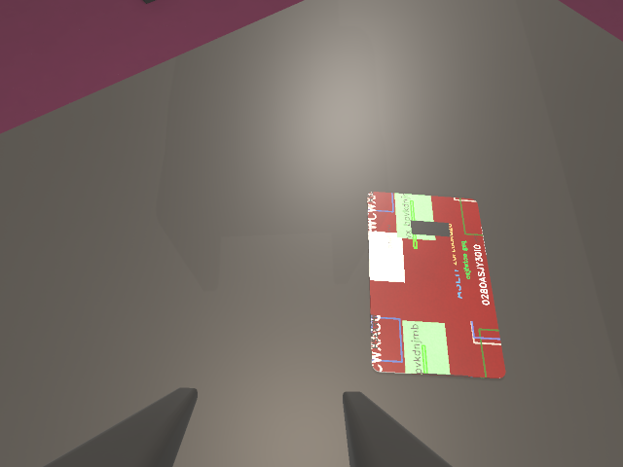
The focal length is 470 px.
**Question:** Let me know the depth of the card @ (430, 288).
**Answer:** 8 inches

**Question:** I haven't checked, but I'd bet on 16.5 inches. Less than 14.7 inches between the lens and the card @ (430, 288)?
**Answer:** Yes

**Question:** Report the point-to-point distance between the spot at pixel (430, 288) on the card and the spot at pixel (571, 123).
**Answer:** 5.5 inches

